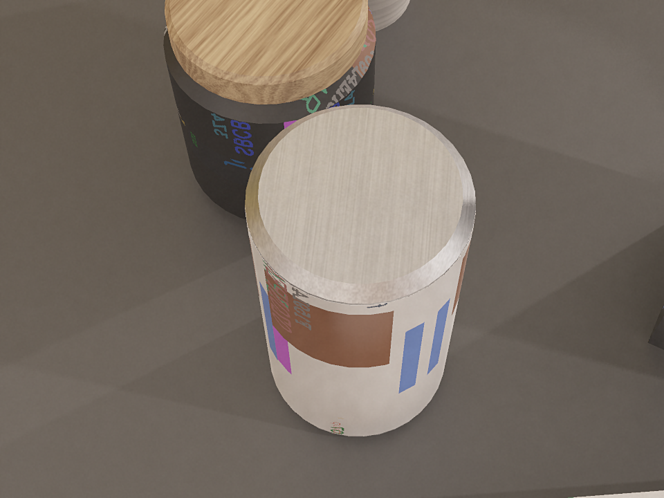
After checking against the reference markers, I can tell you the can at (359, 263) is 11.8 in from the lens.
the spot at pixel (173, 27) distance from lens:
14.6 in
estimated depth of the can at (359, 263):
11.8 in
